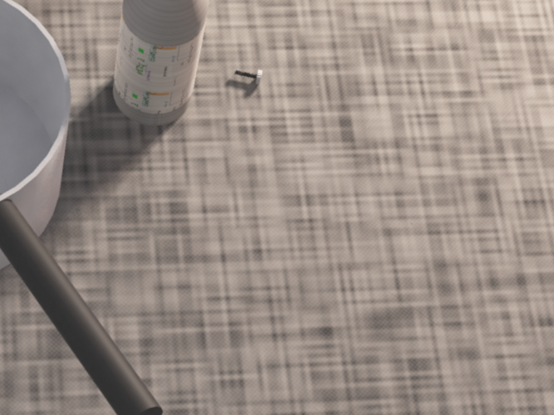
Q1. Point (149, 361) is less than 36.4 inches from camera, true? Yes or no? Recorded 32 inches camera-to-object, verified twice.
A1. Yes

